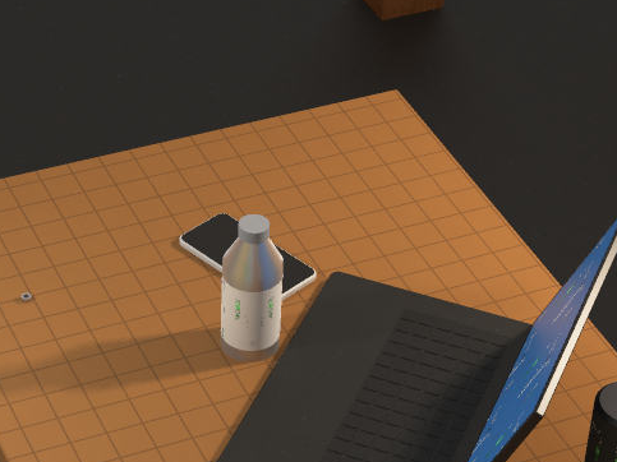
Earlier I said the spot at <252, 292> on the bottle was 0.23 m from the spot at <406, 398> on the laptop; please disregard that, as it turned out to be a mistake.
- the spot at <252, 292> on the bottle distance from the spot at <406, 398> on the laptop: 0.18 m.
